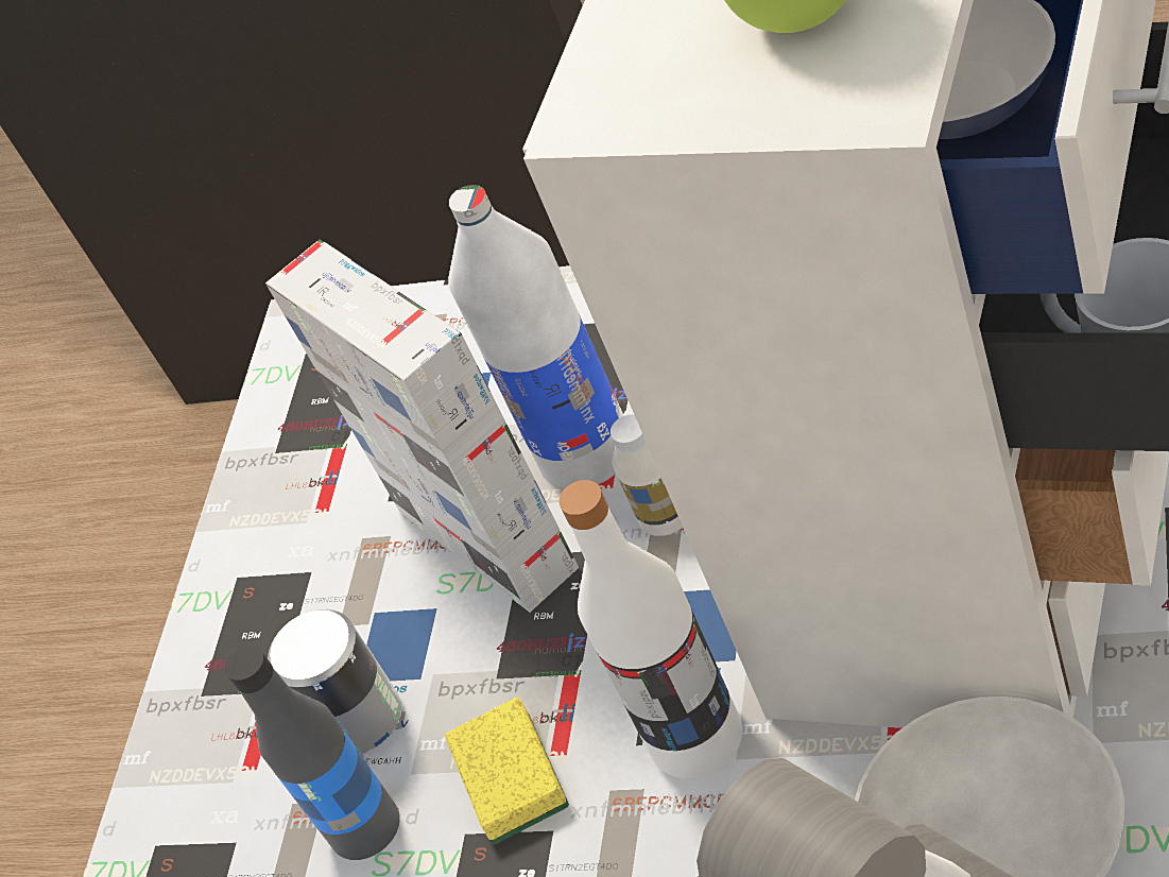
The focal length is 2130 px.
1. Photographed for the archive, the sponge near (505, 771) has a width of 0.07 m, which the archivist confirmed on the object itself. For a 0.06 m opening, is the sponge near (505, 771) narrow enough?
no
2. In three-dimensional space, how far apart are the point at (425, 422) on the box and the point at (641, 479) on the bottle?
The straight-line distance between the point at (425, 422) on the box and the point at (641, 479) on the bottle is 0.23 m.
